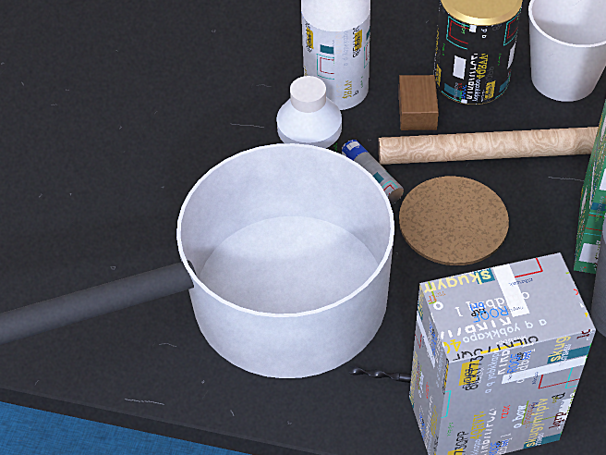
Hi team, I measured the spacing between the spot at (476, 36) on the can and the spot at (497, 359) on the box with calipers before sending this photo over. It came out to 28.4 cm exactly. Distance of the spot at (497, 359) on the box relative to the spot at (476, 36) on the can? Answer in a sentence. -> I get 28.4 cm.
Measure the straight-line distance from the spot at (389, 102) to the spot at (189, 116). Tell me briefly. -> 14.6 cm
